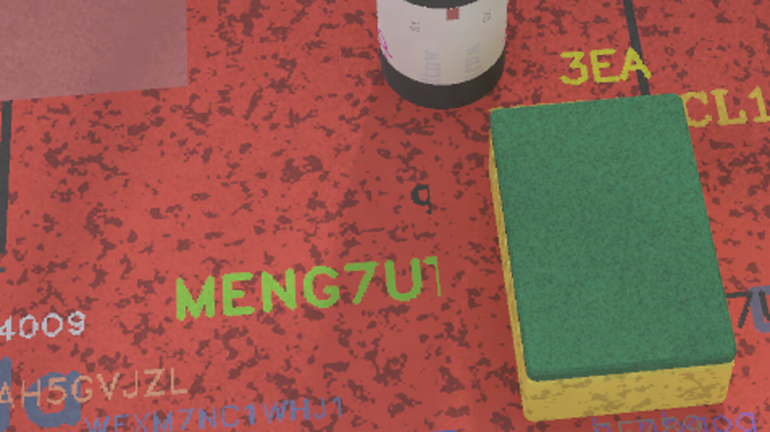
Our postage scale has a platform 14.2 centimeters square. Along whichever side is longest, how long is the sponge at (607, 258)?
approximately 10.3 centimeters
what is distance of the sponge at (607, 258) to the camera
approximately 61.1 centimeters
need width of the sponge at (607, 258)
approximately 6.6 centimeters
